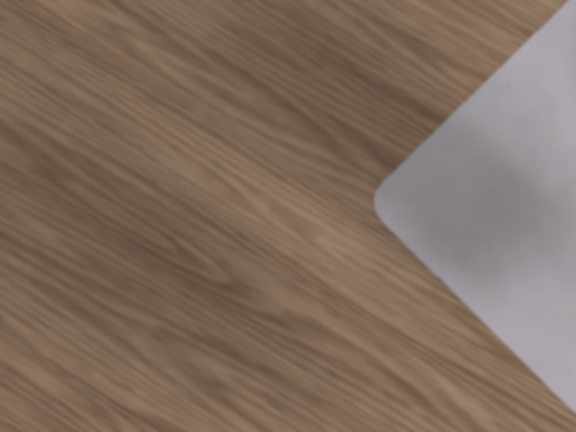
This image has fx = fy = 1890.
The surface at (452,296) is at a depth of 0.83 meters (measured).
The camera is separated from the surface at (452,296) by 0.83 meters.
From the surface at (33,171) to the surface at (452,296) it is 0.195 meters.
